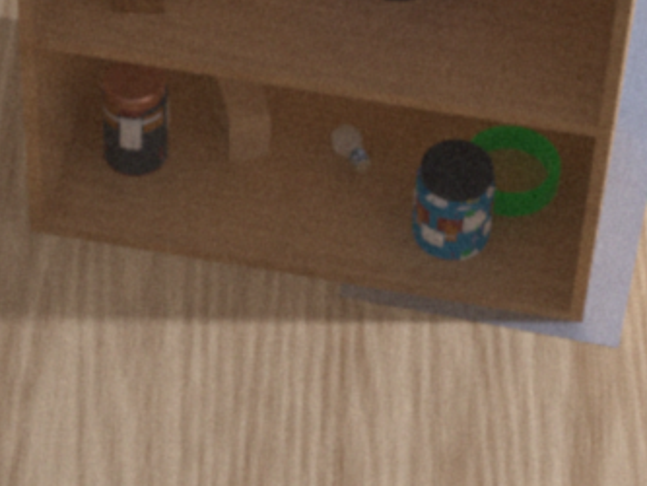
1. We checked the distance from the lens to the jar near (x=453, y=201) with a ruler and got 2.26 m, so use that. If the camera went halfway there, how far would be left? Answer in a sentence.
That would be 1.13 m.
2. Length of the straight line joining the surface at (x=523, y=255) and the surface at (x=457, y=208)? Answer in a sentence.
A straight line from the surface at (x=523, y=255) to the surface at (x=457, y=208) would be 0.08 m long.
